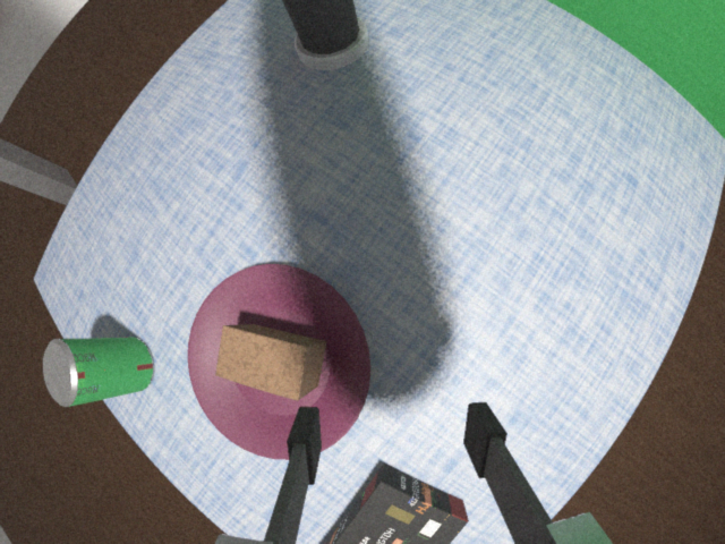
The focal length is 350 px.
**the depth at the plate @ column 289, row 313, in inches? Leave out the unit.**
12.7

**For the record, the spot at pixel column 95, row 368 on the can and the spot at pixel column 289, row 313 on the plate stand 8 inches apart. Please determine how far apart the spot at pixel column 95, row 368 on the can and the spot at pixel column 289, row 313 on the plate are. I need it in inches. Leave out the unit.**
8

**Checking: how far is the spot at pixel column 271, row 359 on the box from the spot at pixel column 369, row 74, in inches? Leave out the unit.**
12.5

